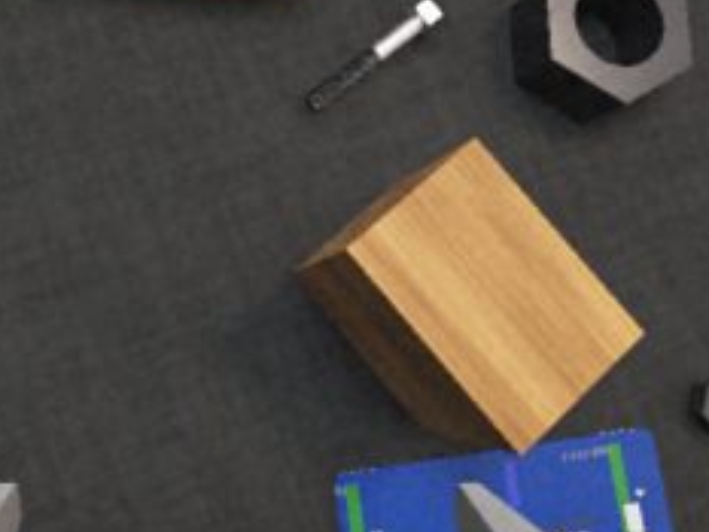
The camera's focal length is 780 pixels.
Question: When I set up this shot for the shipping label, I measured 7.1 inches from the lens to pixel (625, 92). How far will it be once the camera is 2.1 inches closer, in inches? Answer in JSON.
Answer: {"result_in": 5}

